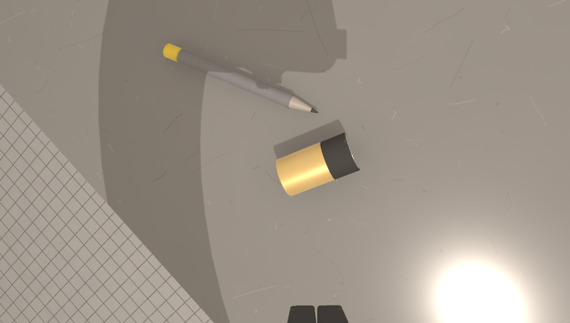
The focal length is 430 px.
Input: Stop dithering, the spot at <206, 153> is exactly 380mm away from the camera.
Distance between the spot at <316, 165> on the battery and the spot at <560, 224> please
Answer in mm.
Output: 188
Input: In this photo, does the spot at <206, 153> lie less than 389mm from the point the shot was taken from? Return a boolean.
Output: true
